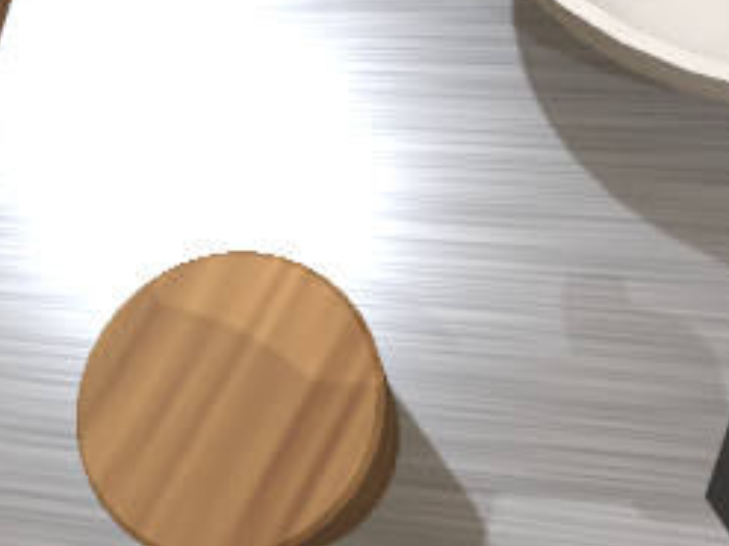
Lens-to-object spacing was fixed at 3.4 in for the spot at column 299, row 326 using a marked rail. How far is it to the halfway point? 1.7 in
